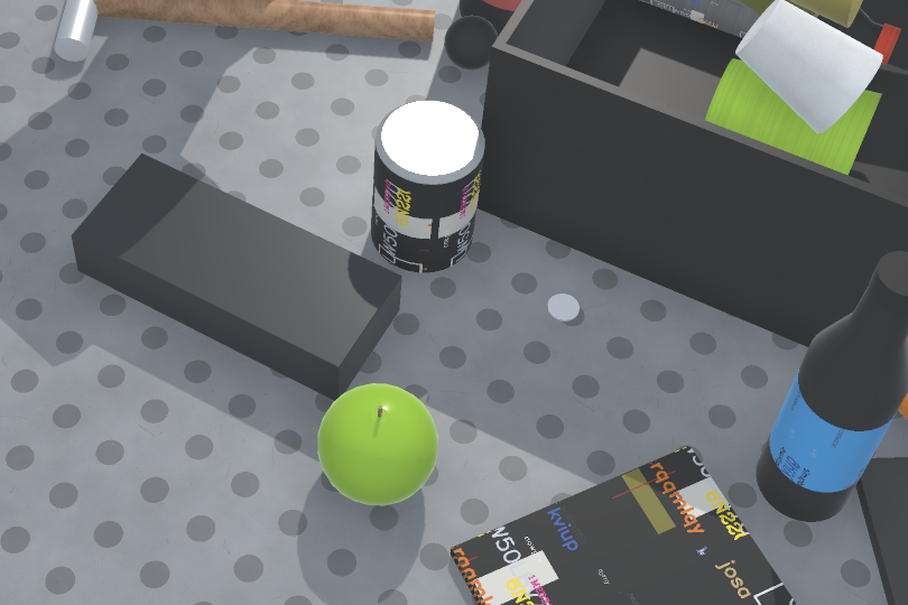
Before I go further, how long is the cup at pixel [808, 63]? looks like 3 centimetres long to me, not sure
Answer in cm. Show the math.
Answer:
Depth: about 106.4 cm
Opposite edges: (759, 18), (856, 99)
Apparent size = sqrt((856 - 759)^2 + (99 - 18)^2) = 126 px
Focal length: about 1590 px
Actual size = depth * apparent size / focal length = 106.4 * 126 / 1590 = 8.4 cm
